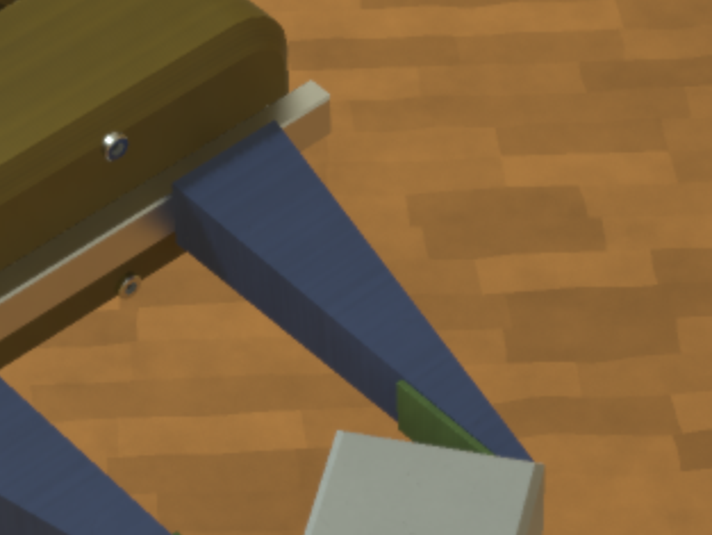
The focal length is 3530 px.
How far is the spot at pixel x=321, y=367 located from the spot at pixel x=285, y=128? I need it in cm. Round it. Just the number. 105
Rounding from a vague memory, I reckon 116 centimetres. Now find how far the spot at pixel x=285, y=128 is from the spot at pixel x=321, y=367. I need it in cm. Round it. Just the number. 105
